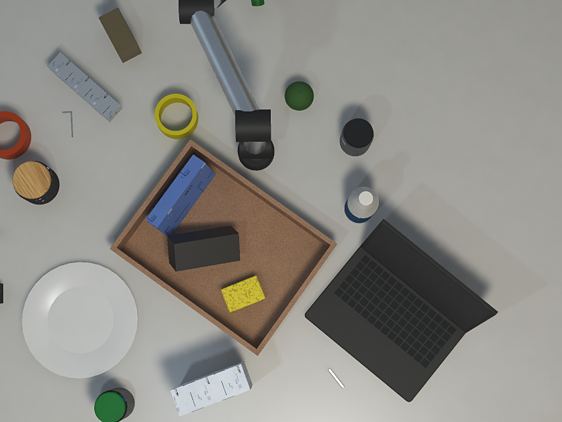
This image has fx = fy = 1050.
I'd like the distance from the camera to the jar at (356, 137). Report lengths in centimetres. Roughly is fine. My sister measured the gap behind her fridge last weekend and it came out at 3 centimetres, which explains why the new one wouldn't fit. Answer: 230 centimetres.
